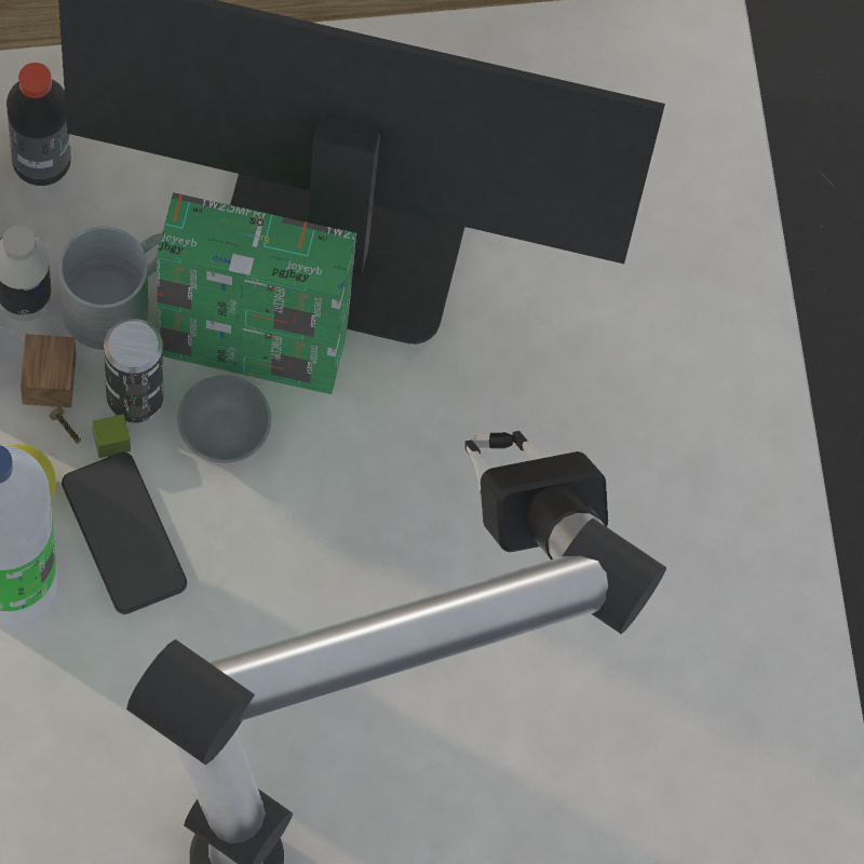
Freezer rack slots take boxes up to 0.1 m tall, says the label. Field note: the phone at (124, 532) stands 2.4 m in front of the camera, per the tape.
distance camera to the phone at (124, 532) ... 2.4 m
